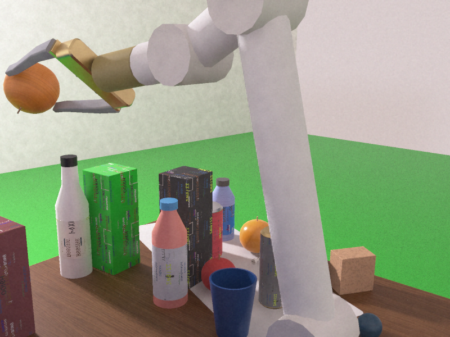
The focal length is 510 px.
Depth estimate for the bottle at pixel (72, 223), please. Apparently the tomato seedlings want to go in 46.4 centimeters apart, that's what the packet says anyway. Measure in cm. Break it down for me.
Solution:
Physical span: about 23.6 cm
Opposite edges: (68, 154), (76, 277)
Span in the image = sqrt((76 - 68)^2 + (277 - 154)^2) = 123 px
Depth = focal length * physical span / span in the image = 510 * 23.6 / 123 = 97.9 cm
